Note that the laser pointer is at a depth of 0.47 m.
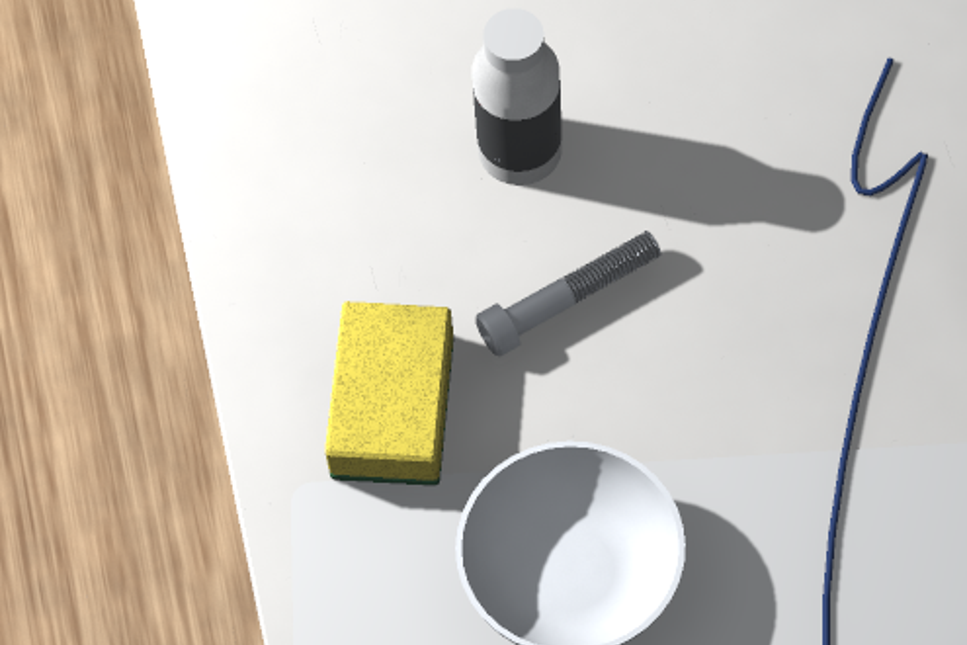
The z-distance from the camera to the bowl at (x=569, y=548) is 1.47 m.
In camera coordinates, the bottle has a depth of 1.49 m.
